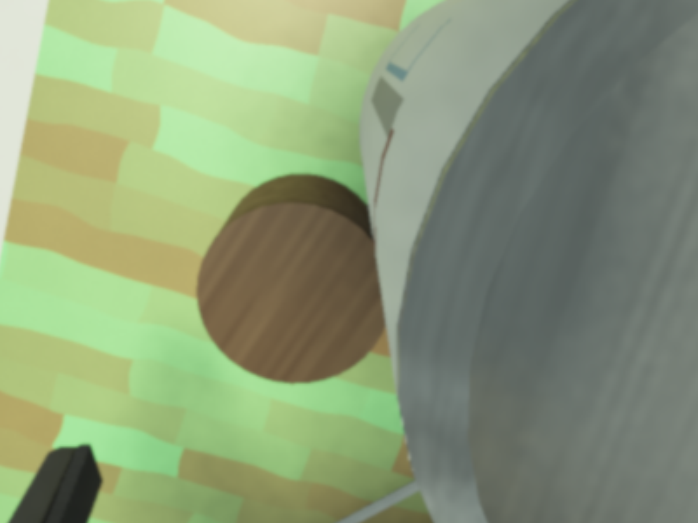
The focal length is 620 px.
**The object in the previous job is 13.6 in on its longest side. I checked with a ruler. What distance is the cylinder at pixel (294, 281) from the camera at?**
About 5.4 in from the camera.

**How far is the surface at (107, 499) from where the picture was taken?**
The depth is 7.6 in.

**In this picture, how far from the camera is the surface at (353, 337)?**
Close to 5.5 in.

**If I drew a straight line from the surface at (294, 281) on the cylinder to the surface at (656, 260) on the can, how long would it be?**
approx 4.1 in

